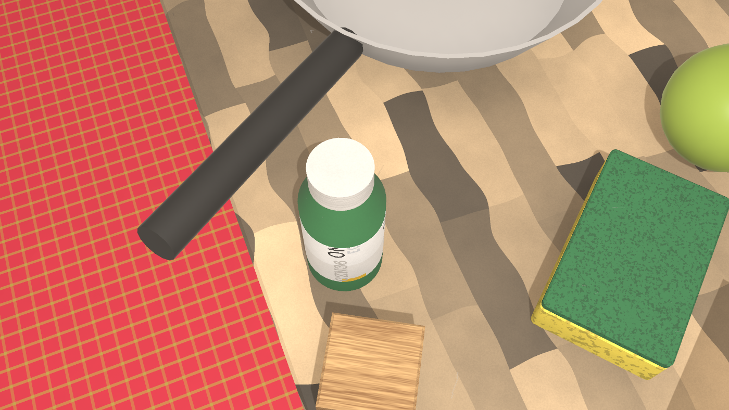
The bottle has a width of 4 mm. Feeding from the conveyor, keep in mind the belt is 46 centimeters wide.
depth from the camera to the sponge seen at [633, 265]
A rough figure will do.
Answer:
37 centimeters
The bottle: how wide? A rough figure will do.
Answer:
4 mm can't be right. It looks like about 4 centimeters.
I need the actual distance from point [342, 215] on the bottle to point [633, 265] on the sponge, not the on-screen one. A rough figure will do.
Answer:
16 centimeters
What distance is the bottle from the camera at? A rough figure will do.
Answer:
32 centimeters
